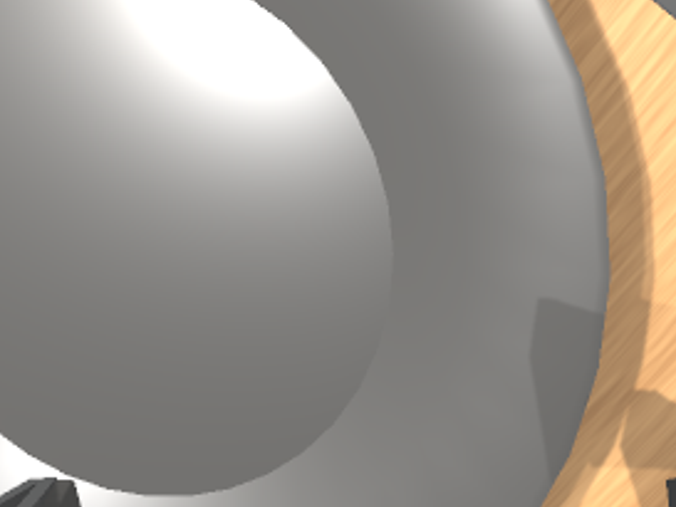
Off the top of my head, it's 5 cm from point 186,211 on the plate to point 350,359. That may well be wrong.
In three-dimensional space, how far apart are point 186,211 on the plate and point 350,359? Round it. 6 cm
